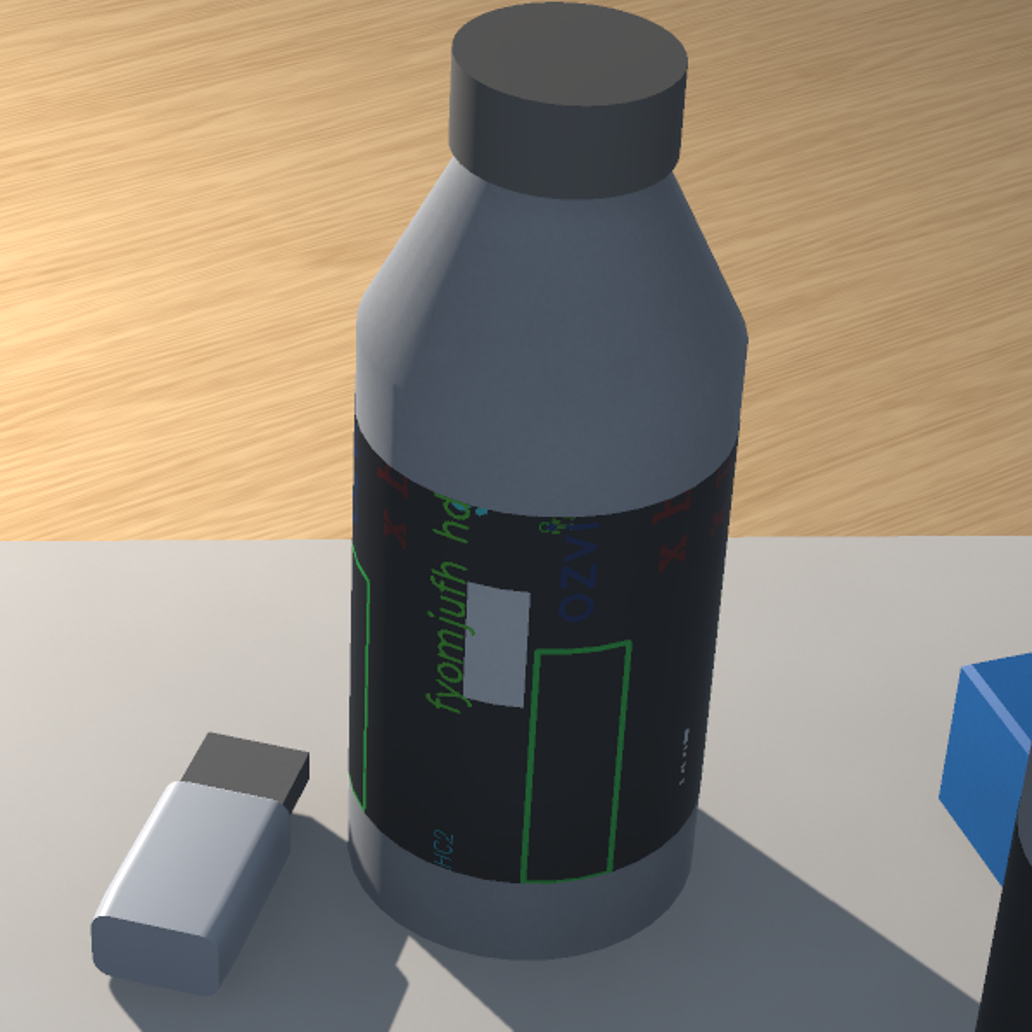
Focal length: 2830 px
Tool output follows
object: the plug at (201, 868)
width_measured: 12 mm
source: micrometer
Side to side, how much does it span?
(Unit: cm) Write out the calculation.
True size ≈ 1.2 cm (given)
So the width is 1.2 cm.
